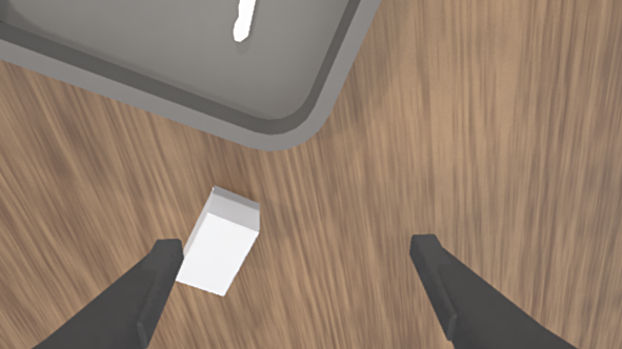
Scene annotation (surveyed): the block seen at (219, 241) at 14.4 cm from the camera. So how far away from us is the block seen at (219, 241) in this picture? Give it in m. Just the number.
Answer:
0.144
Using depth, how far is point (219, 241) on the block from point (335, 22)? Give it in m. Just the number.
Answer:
0.086
